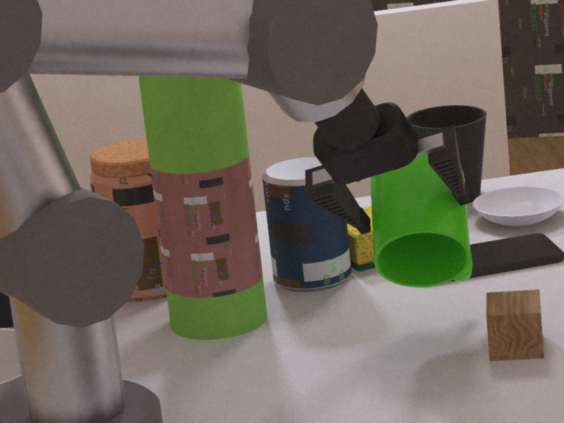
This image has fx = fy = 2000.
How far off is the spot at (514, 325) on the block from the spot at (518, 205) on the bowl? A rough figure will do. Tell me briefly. Somewhere around 38 centimeters.
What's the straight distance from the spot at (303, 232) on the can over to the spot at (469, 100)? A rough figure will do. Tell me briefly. I get 63 centimeters.
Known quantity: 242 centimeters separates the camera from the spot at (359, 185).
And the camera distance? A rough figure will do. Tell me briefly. Using the given value, 242 centimeters.
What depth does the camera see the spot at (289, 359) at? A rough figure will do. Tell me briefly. Depth: 171 centimeters.
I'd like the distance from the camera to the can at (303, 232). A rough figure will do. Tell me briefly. That's 183 centimeters.
